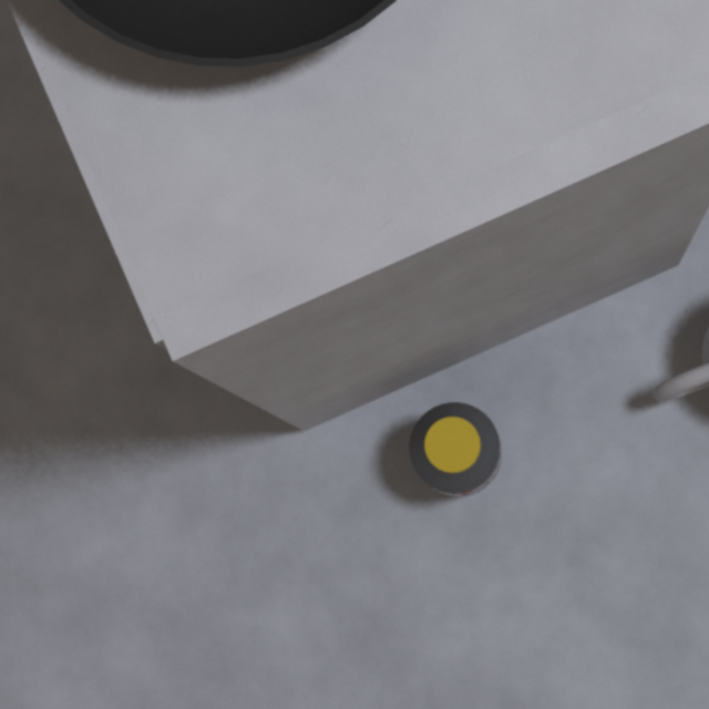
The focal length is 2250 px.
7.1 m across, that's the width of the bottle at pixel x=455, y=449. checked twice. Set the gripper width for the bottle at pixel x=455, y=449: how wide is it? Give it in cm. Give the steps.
7.1 m can't be right, so I'll go by the picture.
Depth ≈ 124.8 cm
Endpoints: (422, 415), (489, 482)
Size in pixels = √((489 - 422)² + (482 - 415)²) = 95 px
True size = depth · size in pixels / focal length = 124.8 · 95 / 2250 = 5.3 cm
